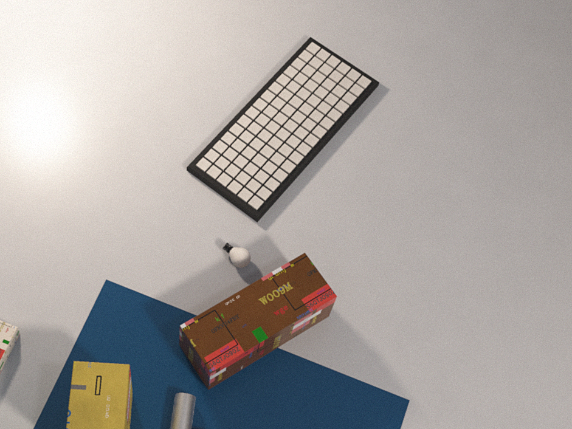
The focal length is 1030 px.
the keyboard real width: 0.4 ft
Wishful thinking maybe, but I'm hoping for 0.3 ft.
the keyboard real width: 0.4 ft
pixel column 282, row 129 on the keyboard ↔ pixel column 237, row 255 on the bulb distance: 0.7 ft
